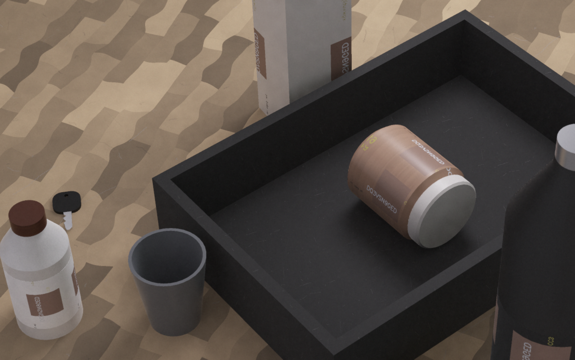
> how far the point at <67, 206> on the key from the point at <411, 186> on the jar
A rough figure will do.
0.3 m
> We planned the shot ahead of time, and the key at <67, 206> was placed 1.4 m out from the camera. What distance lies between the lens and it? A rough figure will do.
1.4 m
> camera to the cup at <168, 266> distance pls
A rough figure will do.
1.3 m
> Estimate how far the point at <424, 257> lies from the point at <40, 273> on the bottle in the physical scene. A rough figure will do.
0.4 m
